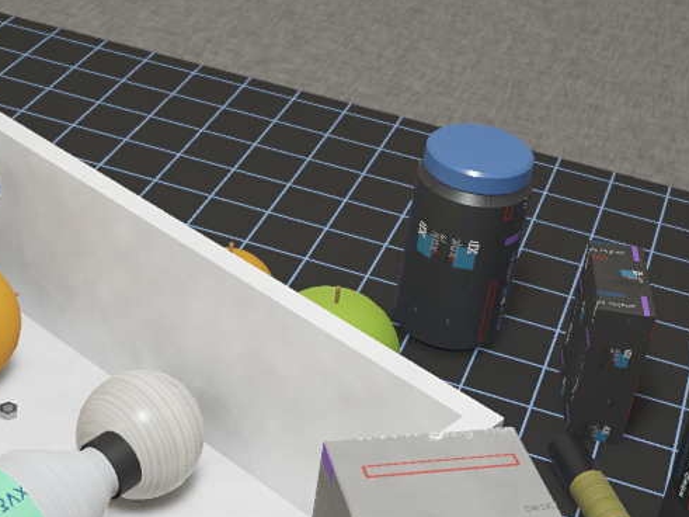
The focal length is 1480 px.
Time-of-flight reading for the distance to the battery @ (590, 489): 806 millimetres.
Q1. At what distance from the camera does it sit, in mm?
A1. 806 millimetres

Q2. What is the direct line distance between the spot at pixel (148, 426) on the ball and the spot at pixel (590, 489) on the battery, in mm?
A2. 243 millimetres

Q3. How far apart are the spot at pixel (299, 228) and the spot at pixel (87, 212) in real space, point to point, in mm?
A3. 236 millimetres

